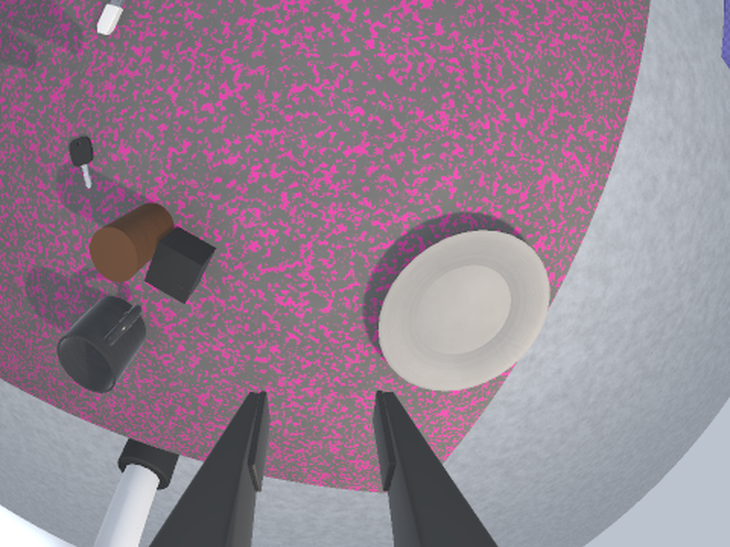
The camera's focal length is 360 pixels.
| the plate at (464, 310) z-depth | 34.9 centimetres. |
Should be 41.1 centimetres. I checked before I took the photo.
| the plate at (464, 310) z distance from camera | 41.1 centimetres. |
